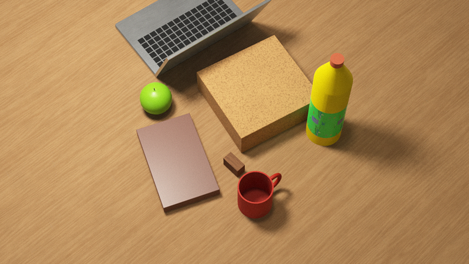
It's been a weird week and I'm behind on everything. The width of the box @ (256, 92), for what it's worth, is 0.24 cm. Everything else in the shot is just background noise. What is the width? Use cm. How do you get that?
0.24 cm can't be right, so I'll go by the picture.
Distance ~ 188.5 cm
Endpoints: (215, 114), (300, 70)
Span in the image = sqrt((300 - 215)**2 + (114 - 70)**2) = 96 px
Focal length ~ 750 px
True span = distance * span in the image / focal length = 188.5 * 96 / 750 = 24.1 cm
